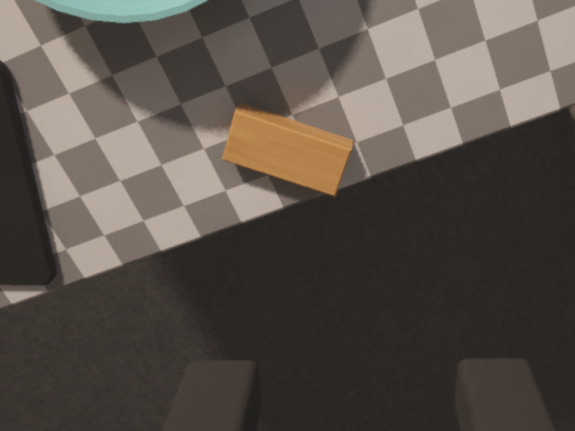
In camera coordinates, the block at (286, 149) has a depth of 36.9 centimetres.
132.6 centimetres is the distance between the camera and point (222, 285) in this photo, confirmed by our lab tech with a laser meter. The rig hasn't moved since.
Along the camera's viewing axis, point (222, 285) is 132.6 centimetres out.
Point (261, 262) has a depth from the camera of 129.4 centimetres.
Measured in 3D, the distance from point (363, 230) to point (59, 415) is 82.9 centimetres.
